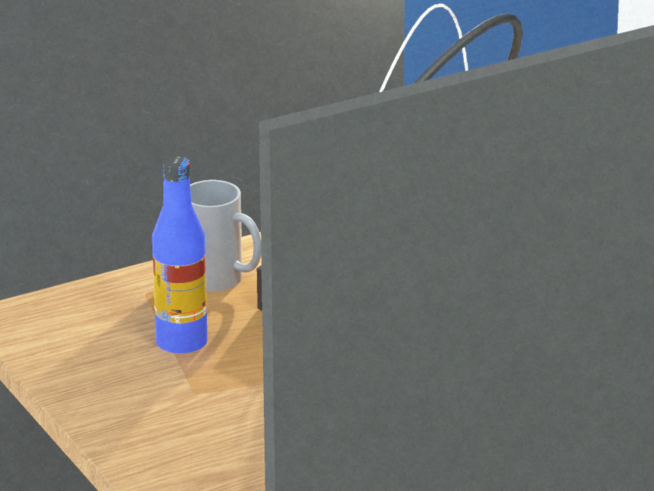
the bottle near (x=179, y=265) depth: 3.5 m
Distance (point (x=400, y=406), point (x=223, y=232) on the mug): 0.8 m
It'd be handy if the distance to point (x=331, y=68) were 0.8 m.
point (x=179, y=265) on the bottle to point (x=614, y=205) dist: 0.7 m
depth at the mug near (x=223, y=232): 3.6 m
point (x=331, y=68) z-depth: 4 m
